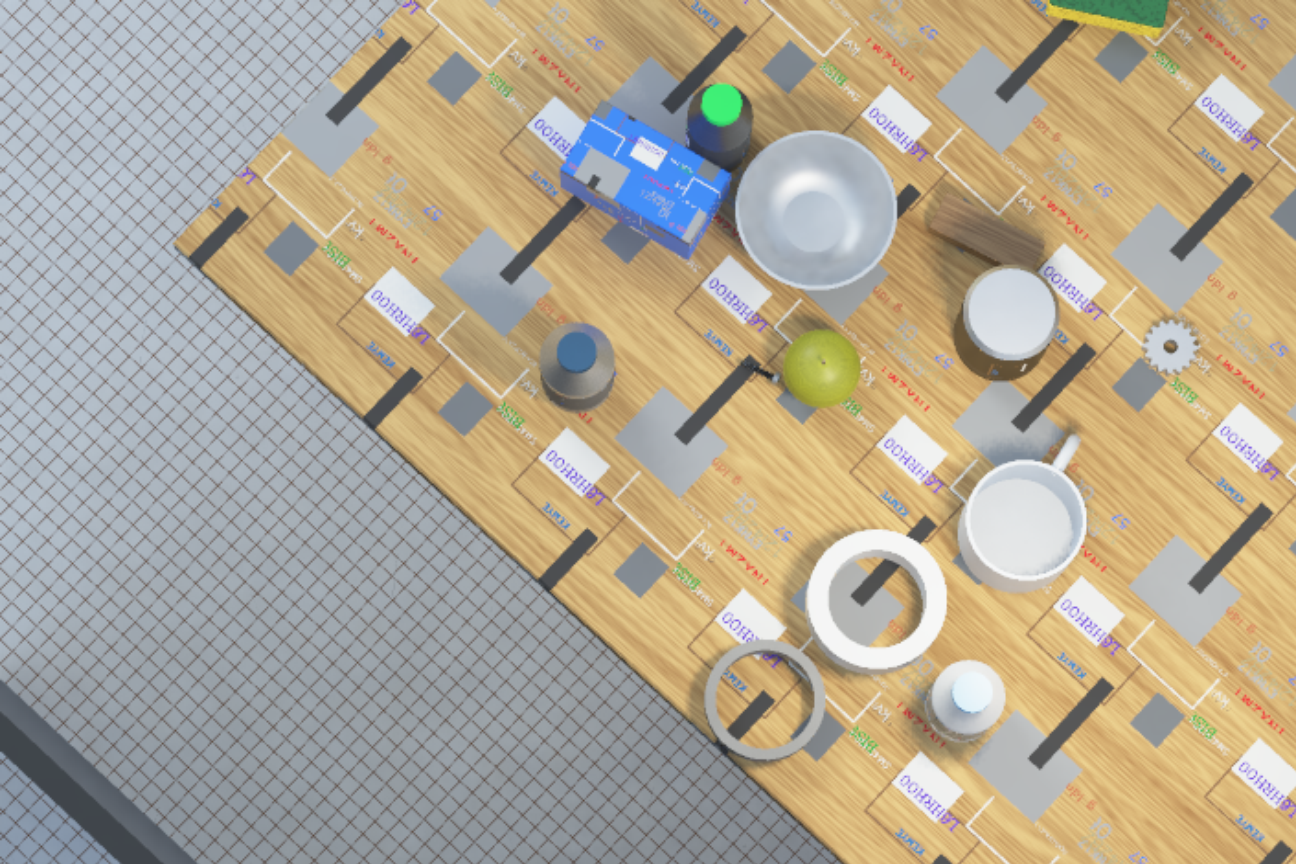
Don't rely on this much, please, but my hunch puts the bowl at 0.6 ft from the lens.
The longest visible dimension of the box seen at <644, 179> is 0.4 ft.
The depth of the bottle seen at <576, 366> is 11.9 ft.
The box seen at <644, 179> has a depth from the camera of 12.1 ft.
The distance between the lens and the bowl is 12.4 ft.
